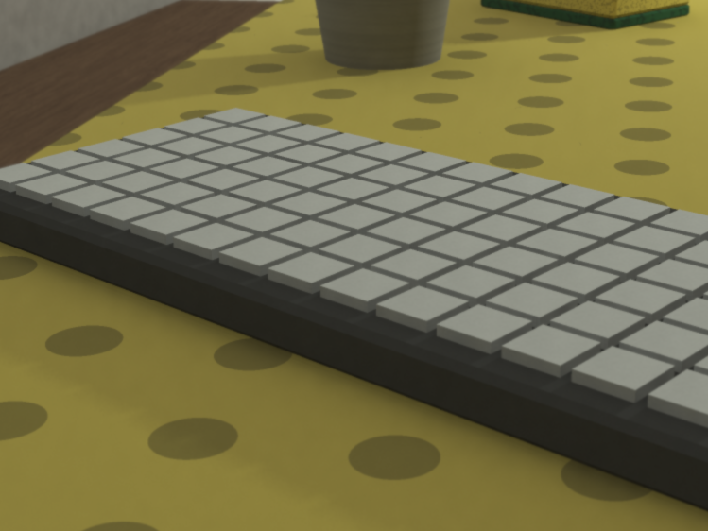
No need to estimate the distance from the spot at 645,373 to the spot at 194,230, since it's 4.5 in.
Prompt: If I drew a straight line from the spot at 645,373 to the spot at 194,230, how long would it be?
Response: 4.5 in

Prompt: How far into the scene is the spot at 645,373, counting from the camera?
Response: 8.9 in

